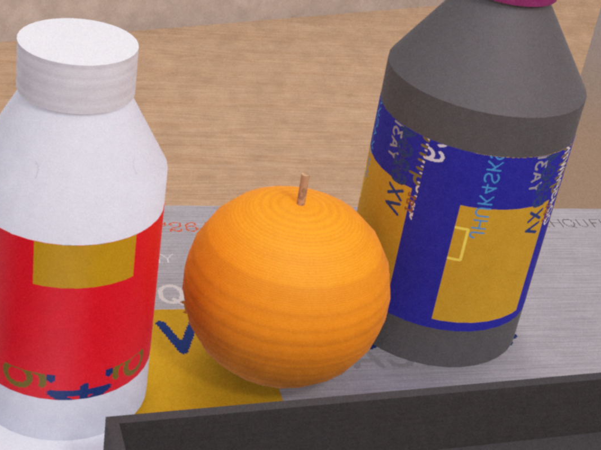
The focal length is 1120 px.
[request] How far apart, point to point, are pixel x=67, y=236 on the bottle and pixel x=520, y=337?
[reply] 0.18 m
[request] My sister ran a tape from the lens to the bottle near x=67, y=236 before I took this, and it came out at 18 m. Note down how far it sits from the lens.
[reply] Roughly 0.281 m. The 18 m figure must have the wrong number or unit.
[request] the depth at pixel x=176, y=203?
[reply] 2.267 m
